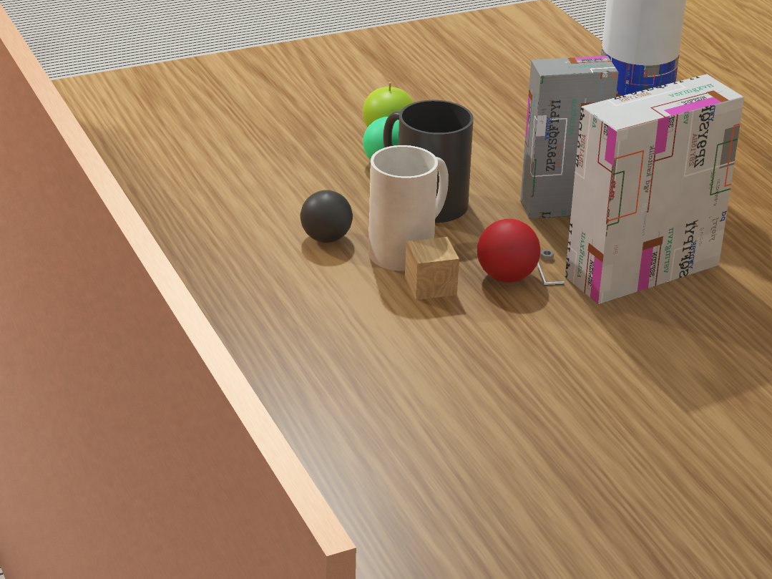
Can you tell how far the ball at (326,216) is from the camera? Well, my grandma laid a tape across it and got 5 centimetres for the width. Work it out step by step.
True span = 5.0 cm (your figure)
Opposite edges: (300, 216), (352, 216)
Apparent span = 352 - 300 = 52 px
Focal length ≈ 1740 px
Distance from the camera = focal length · true span / apparent span = 1740 · 5.0 / 52 = 167.3 cm
